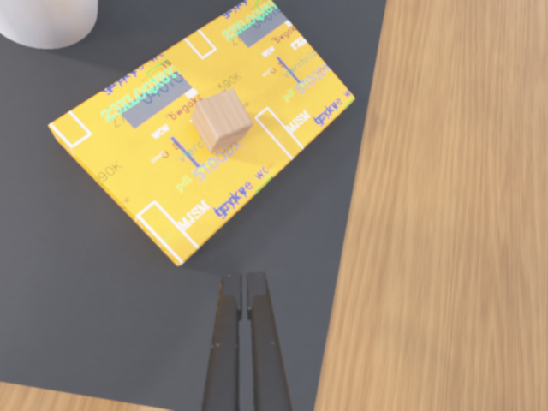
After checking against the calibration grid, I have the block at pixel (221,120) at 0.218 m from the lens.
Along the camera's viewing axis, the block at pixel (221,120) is 0.218 m out.
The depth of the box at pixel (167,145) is 0.23 m.
